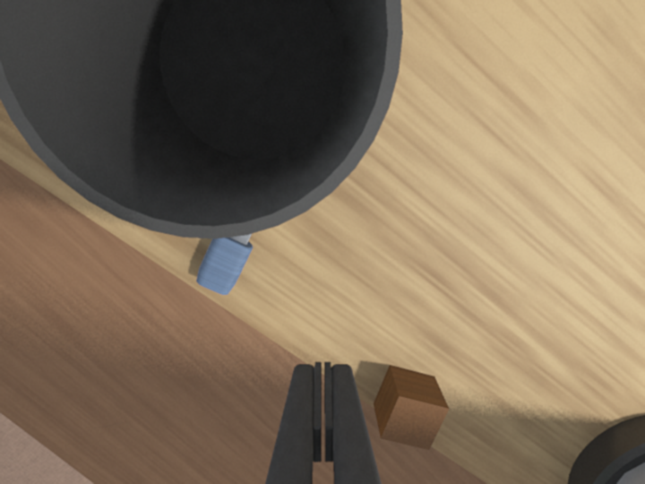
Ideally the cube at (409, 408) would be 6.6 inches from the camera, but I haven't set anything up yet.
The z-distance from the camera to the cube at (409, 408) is 8.5 inches.
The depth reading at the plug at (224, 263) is 8.1 inches.
